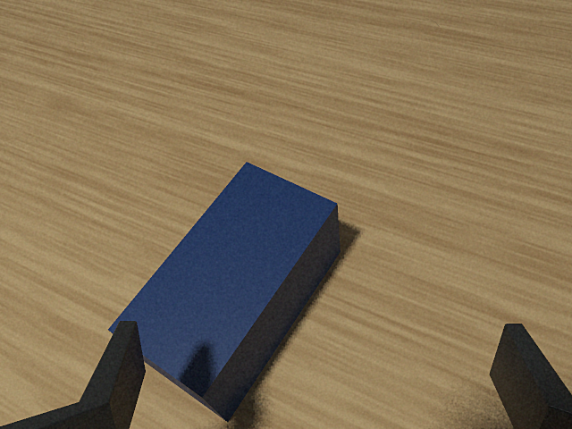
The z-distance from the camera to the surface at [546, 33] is 249 mm.
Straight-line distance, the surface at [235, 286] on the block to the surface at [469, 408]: 83 mm.
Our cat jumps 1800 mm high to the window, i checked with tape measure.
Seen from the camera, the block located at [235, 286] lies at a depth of 158 mm.
